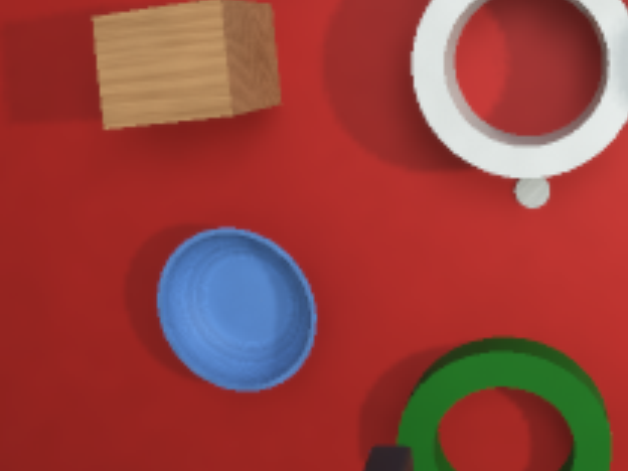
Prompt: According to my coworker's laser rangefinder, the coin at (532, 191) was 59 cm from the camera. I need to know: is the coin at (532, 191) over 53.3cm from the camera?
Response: yes

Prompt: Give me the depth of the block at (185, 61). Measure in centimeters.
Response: 53.1

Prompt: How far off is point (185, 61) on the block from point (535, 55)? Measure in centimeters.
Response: 23.4

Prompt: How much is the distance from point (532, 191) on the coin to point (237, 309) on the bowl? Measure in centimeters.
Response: 23.8

